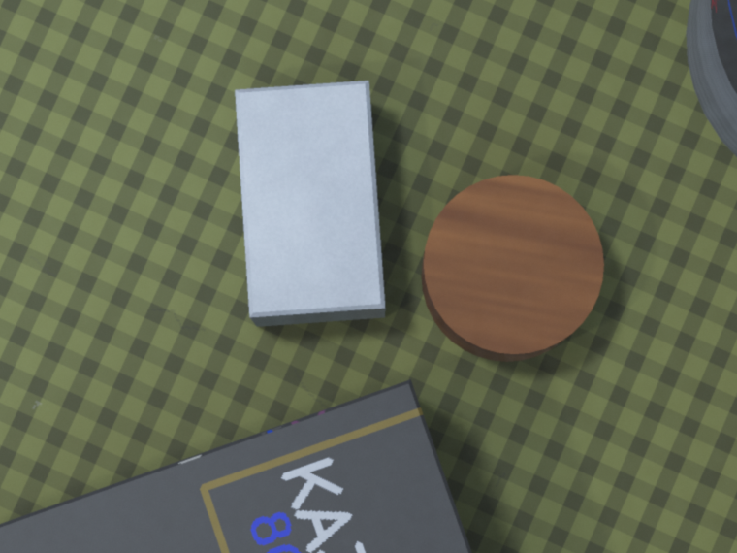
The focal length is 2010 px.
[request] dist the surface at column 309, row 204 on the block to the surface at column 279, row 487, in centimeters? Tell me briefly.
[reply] ~7.7 cm
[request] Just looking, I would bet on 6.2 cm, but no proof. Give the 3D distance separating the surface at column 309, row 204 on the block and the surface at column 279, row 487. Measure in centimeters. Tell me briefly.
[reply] Around 7.7 cm, point to point.
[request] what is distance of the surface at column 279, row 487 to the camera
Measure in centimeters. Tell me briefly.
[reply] Maybe 45.6 cm.
